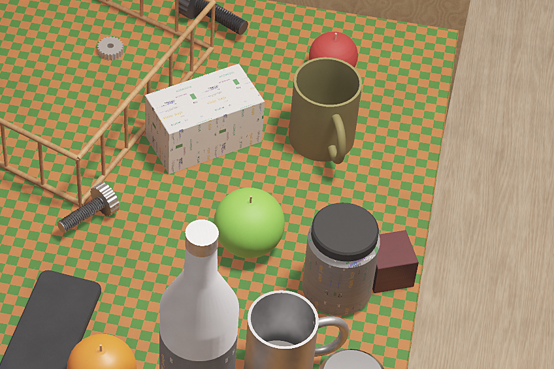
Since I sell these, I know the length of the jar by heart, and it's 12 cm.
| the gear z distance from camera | 191 cm |
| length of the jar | 12 cm |
